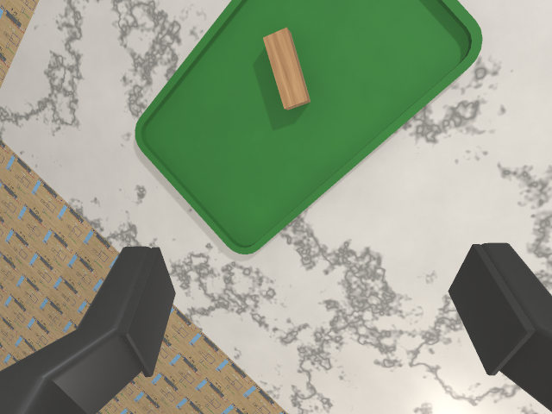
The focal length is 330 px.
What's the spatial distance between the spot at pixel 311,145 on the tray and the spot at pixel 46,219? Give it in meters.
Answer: That's roughly 1.499 meters.
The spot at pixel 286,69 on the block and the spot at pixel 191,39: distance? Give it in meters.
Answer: They're about 0.115 meters apart.
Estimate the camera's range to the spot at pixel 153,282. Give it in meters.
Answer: 0.095 meters, roughly.
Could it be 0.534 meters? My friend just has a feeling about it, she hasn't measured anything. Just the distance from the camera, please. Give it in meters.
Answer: Roughly 0.095 meters from the viewpoint.
